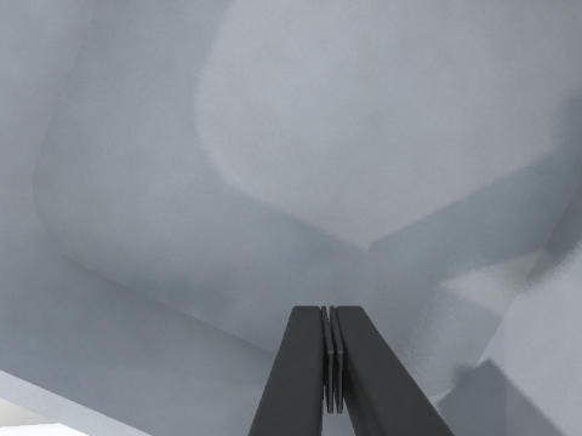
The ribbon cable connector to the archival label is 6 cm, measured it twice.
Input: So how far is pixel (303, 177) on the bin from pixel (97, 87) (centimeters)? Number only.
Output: 6.7
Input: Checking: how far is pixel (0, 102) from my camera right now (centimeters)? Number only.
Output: 15
